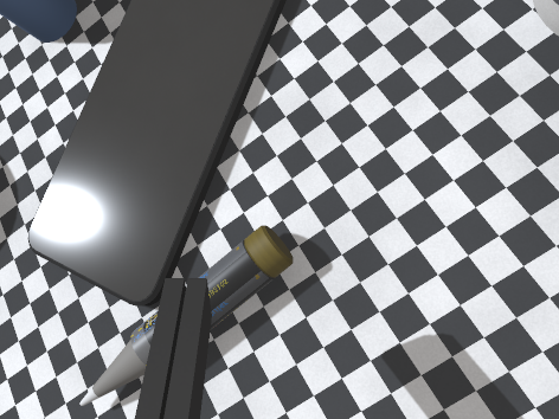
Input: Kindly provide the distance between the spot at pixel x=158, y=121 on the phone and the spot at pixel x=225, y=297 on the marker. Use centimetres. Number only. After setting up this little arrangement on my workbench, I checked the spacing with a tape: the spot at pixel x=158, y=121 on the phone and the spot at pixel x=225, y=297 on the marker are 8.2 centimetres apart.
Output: 8.2
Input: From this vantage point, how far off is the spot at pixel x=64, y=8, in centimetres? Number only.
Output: 23.7
